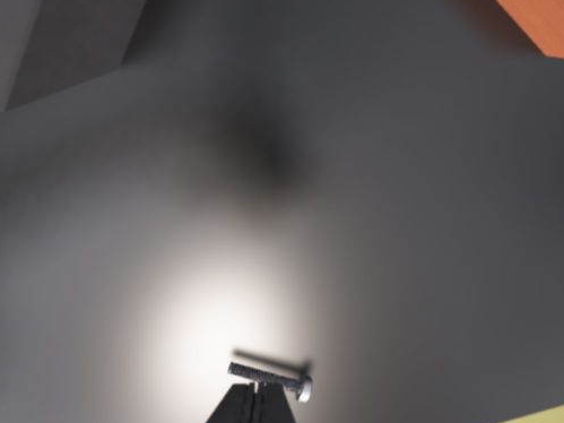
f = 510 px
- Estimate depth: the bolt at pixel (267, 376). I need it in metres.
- Approx. 0.221 m.
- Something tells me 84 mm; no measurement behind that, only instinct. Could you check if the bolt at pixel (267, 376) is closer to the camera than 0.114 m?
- Nope.
